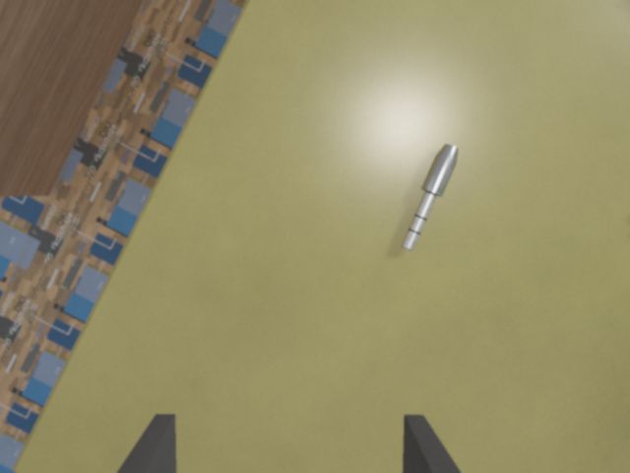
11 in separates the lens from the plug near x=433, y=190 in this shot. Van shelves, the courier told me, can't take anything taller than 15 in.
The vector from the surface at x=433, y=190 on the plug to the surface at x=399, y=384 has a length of 4 in.
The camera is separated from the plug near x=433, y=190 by 11 in.
